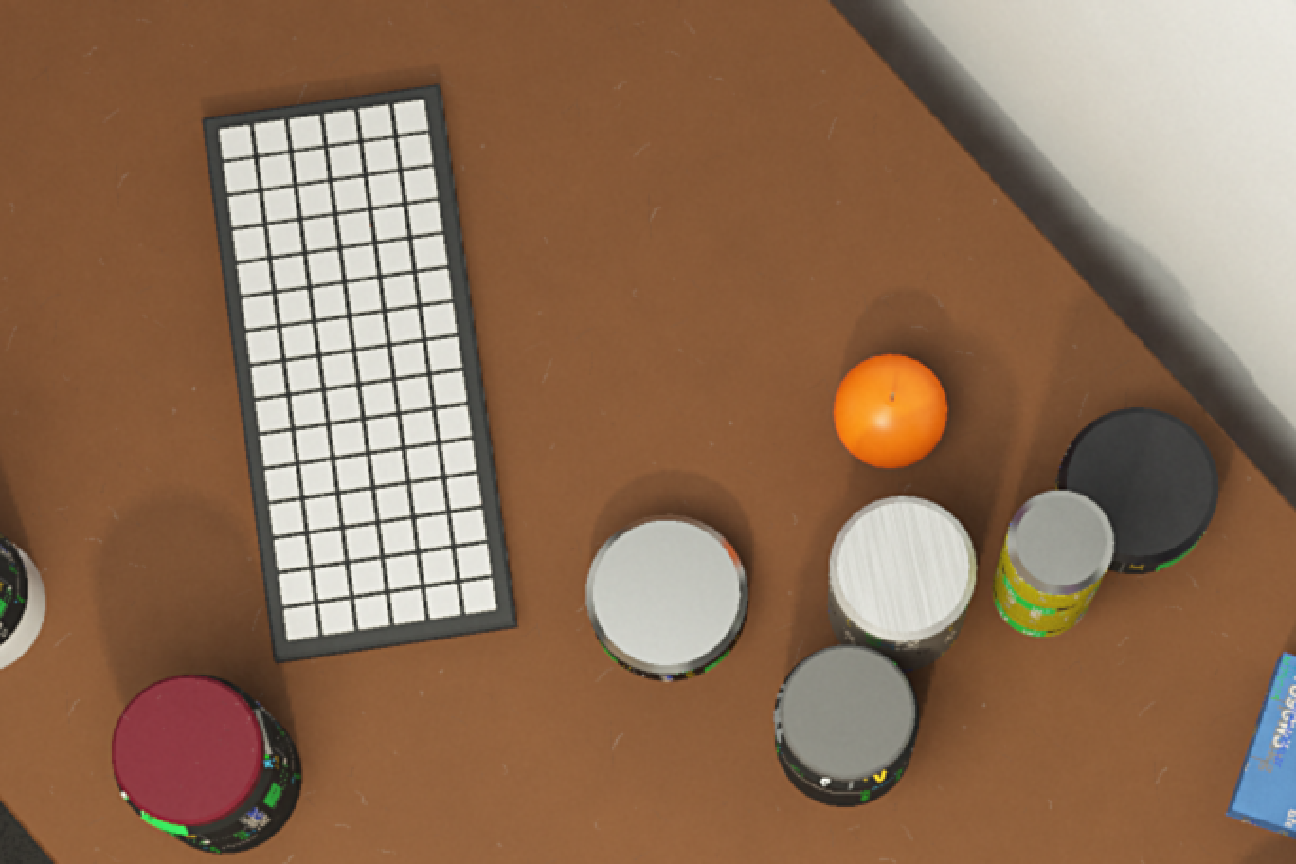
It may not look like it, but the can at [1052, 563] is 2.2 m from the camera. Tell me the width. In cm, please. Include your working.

Distance from the camera = 220.0 cm (as stated)
Edge pixels: (1004, 540), (1097, 587)
Apparent size = sqrt((1097 - 1004)^2 + (587 - 540)^2) = 104 px
Focal length ≈ 3340 px
Physical size = distance from the camera * apparent size / focal length = 220.0 * 104 / 3340 = 6.9 cm
